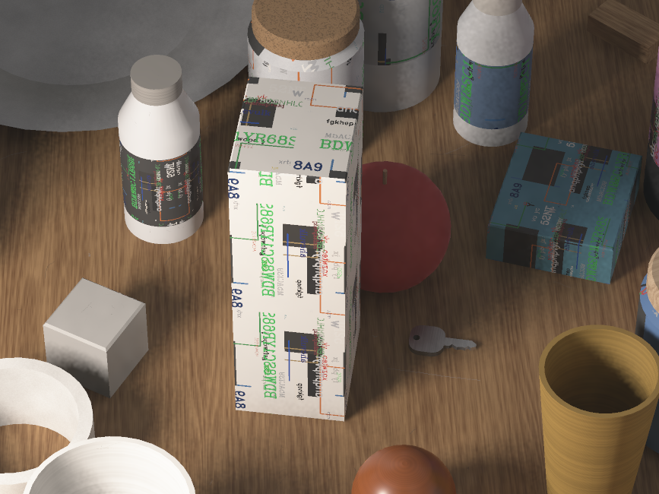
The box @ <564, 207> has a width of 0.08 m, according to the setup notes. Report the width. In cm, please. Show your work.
Real span ≈ 8.0 cm (your figure)
There's nothing to calculate: the width is 8.0 cm.
